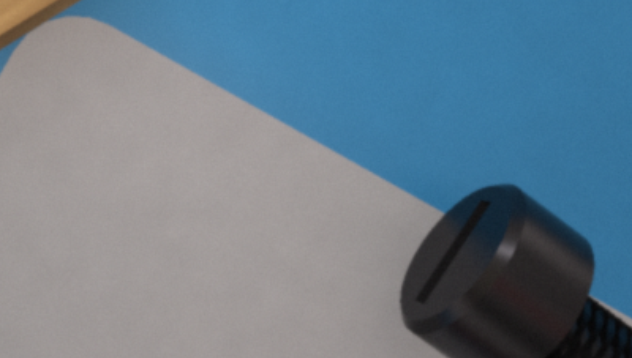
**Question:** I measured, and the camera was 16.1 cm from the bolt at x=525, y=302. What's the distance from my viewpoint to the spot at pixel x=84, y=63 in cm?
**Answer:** 17.4 cm

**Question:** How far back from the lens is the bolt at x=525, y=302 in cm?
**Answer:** 16.1 cm

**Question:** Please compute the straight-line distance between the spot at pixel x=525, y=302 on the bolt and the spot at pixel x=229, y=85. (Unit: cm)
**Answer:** 7.6 cm

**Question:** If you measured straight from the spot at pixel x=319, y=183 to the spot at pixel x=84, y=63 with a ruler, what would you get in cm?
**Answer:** 5.8 cm

